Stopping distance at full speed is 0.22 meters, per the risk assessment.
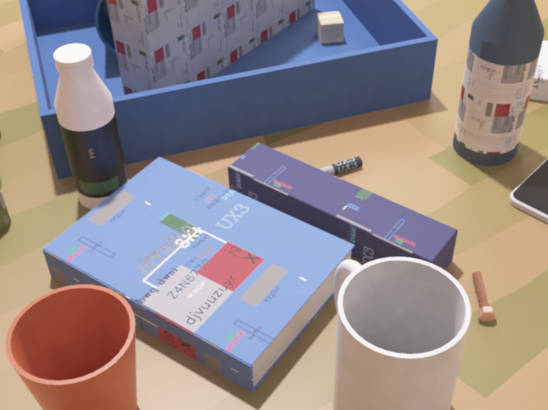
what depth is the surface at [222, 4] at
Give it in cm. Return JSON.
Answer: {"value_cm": 84.9}
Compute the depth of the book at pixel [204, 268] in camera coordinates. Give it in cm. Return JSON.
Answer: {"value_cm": 62.4}
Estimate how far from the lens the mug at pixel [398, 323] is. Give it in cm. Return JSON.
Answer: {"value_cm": 55.8}
